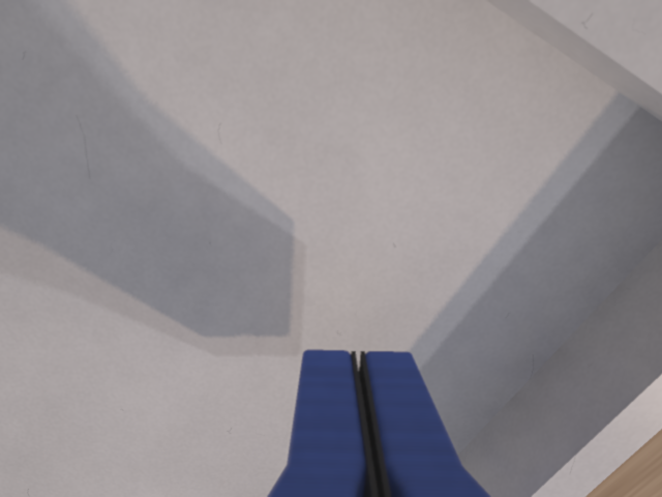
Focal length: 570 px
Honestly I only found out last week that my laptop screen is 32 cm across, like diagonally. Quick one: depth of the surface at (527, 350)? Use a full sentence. The surface at (527, 350) sits 10.7 cm from the camera.
